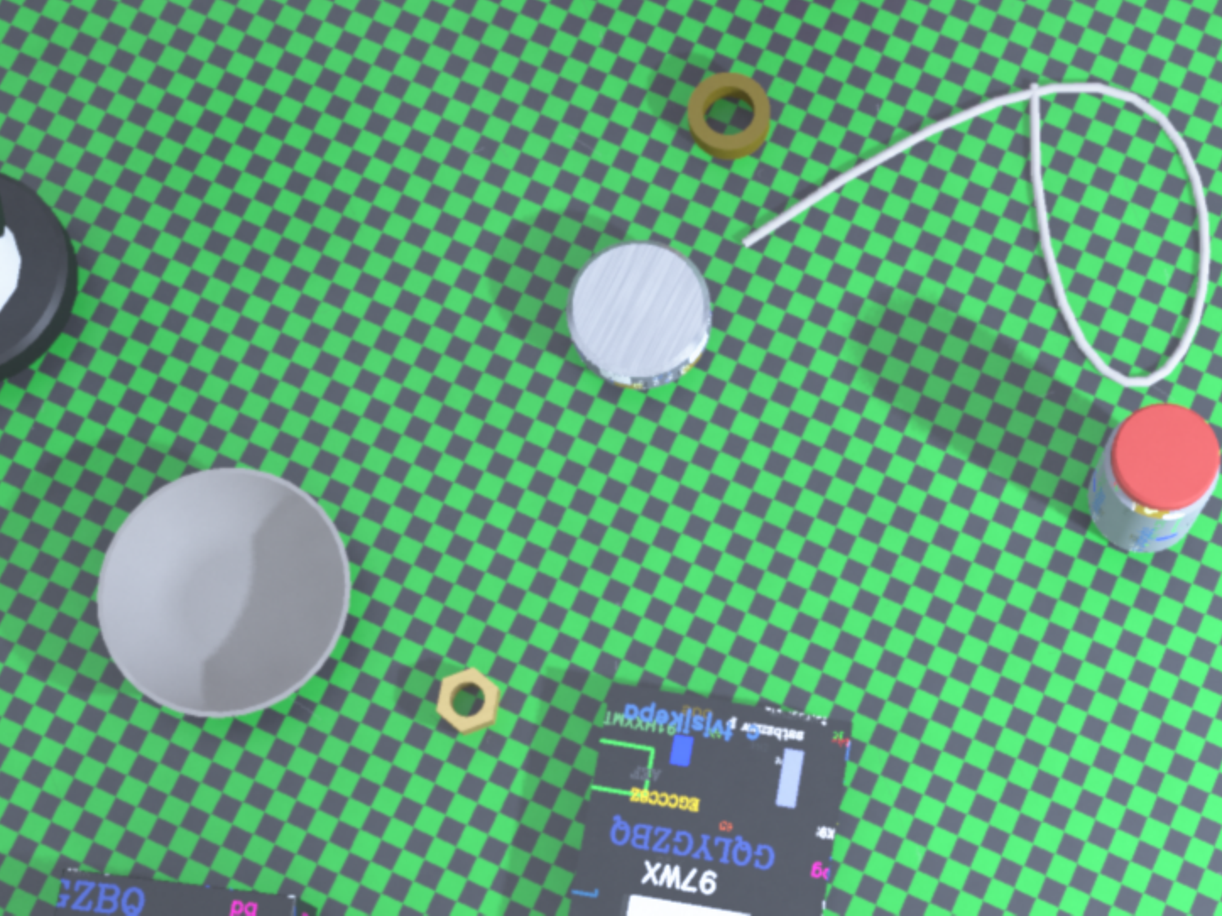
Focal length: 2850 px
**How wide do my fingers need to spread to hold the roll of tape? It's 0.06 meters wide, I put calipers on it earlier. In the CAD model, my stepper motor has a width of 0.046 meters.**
The span of the roll of tape from edge to edge is 0.06 meters.

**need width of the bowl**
For the bowl, the width is 0.17 meters.

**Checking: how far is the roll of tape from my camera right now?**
The camera sees the roll of tape at a depth of 2.12 meters.

